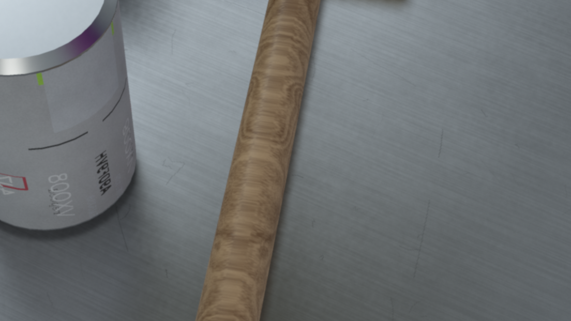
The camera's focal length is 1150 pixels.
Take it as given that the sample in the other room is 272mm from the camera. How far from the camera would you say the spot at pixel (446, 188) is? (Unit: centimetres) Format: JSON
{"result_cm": 51.5}
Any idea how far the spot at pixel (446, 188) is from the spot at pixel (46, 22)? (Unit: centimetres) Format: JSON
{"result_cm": 19.6}
